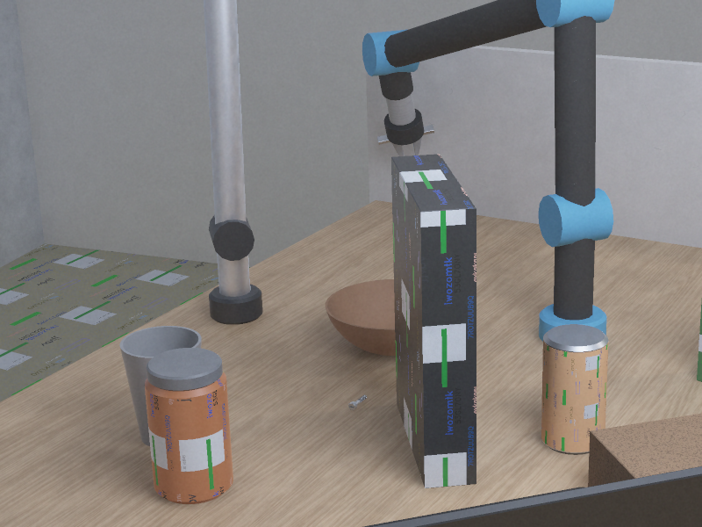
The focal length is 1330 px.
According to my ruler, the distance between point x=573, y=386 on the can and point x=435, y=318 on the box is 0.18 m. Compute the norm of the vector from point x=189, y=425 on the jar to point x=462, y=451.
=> 0.26 m.
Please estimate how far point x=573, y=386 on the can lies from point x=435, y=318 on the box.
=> 0.18 m.
